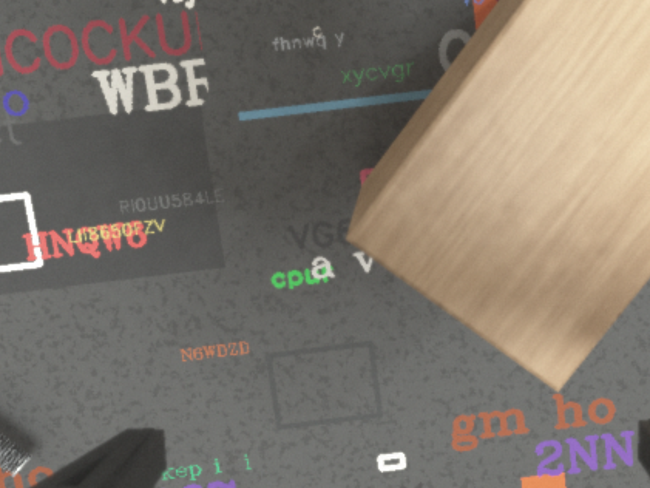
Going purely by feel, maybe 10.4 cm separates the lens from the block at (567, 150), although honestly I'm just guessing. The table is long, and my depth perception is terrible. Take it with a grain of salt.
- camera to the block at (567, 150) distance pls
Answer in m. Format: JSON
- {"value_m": 0.114}
